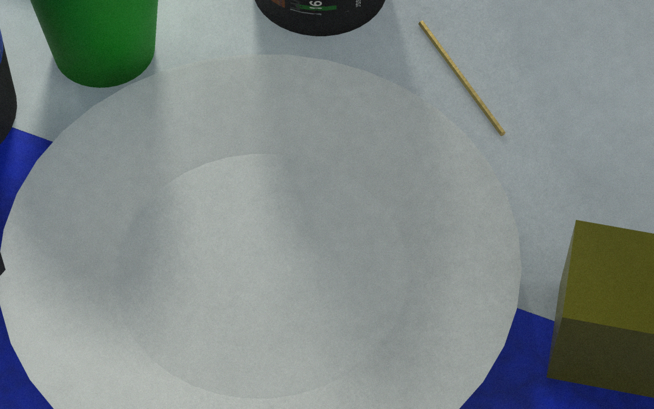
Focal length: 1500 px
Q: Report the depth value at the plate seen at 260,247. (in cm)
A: 65.1 cm
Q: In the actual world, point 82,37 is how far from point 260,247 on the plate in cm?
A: 12.6 cm
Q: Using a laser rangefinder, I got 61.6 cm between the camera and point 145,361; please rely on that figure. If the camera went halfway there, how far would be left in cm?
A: 30.8 cm
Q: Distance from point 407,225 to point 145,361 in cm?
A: 13 cm
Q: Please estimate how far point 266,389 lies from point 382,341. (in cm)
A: 5.3 cm
